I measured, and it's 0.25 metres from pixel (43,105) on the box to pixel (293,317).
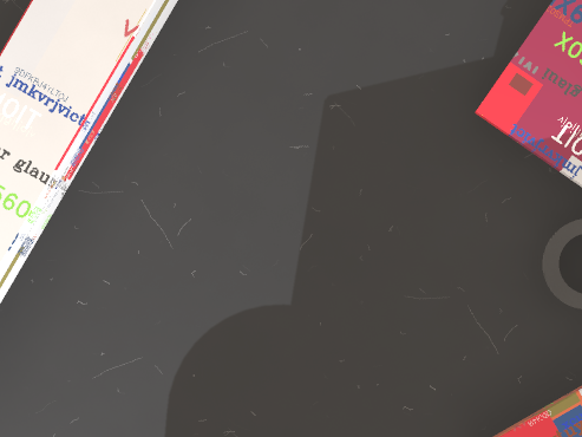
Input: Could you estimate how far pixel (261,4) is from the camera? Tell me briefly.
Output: It's 2.94 metres away.
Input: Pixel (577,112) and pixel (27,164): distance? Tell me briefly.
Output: Straight line: 0.33 metres.
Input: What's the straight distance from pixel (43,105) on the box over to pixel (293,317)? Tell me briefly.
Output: It comes to 0.25 metres.
